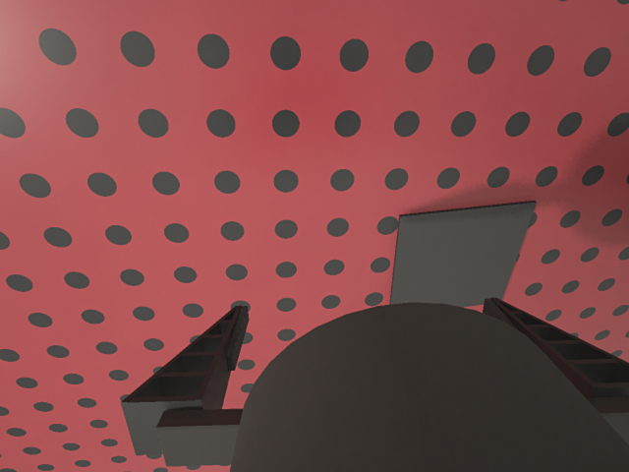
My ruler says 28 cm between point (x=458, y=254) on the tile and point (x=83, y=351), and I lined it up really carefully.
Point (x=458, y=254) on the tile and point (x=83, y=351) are 28 cm apart.
